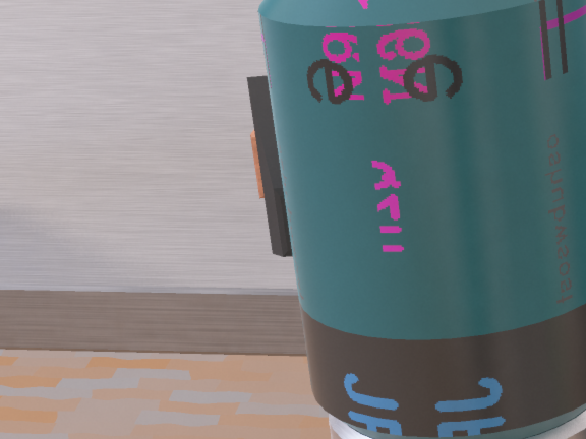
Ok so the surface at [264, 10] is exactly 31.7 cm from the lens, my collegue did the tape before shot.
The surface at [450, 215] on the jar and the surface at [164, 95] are 66.5 cm apart.
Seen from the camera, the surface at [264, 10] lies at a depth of 31.7 cm.
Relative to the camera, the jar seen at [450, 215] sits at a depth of 30.2 cm.
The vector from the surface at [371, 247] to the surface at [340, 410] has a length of 3.9 cm.
